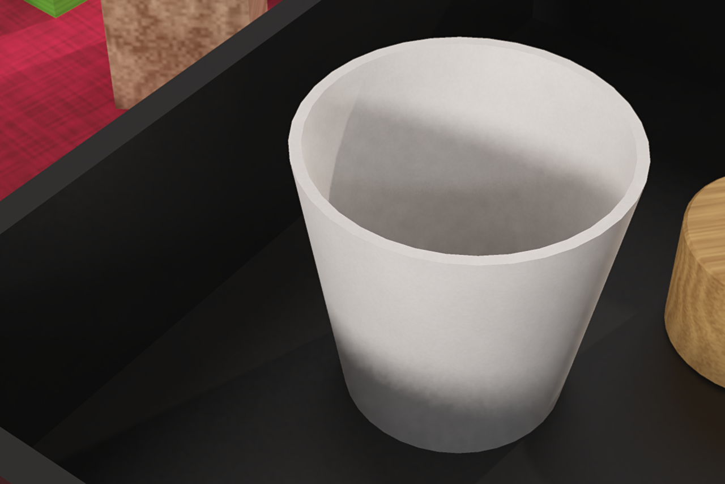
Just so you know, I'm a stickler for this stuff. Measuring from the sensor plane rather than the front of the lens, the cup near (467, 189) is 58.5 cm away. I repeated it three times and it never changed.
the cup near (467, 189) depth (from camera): 58.5 cm
